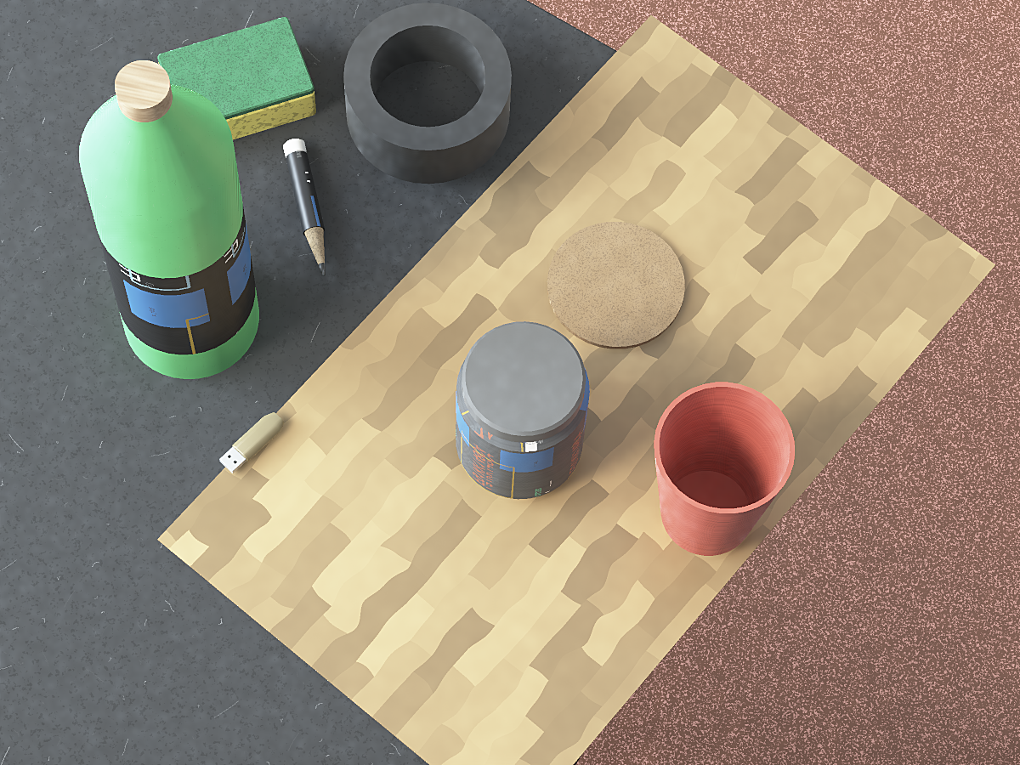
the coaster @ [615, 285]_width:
9 cm
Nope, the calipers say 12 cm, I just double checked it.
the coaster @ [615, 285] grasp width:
12 cm
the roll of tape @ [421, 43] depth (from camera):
241 cm
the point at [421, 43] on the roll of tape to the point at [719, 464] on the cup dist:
47 cm
